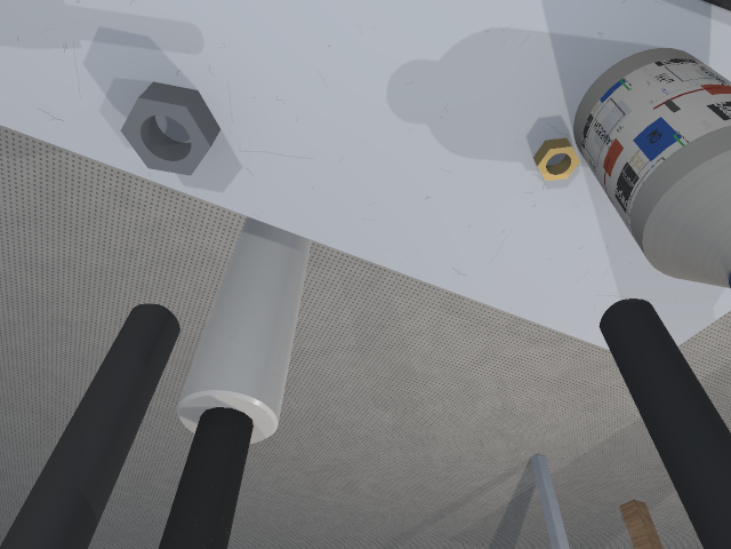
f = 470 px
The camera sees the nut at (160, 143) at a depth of 25.2 centimetres.
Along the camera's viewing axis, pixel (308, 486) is 214.4 centimetres out.
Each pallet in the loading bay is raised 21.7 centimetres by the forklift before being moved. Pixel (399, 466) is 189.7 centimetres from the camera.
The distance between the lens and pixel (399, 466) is 189.7 centimetres.
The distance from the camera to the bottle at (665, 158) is 16.7 centimetres.
